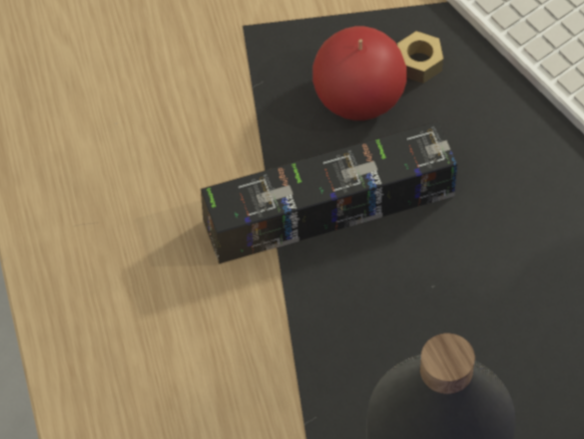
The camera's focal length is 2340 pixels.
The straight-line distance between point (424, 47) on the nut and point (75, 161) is 1 foot.
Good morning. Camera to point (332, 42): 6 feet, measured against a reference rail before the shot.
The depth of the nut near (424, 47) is 6 feet.
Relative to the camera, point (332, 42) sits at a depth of 6 feet.
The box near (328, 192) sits 6 feet from the camera.
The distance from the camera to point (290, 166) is 6 feet.
